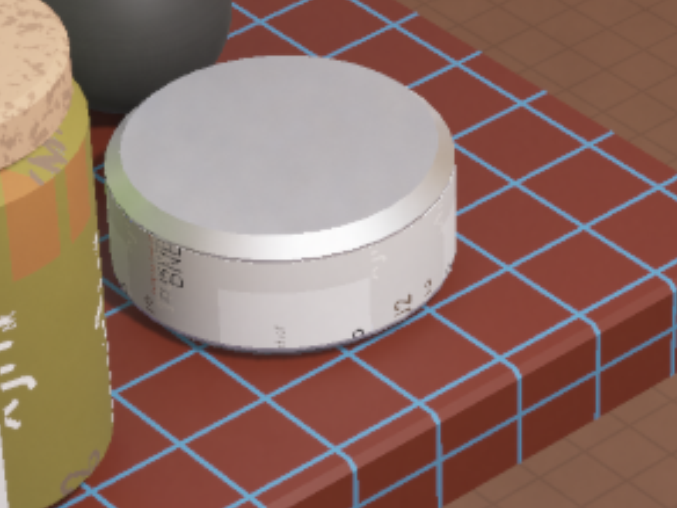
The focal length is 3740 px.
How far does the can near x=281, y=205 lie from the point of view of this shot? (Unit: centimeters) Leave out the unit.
88.3

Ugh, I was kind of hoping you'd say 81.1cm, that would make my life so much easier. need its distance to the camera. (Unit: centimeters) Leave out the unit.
88.3

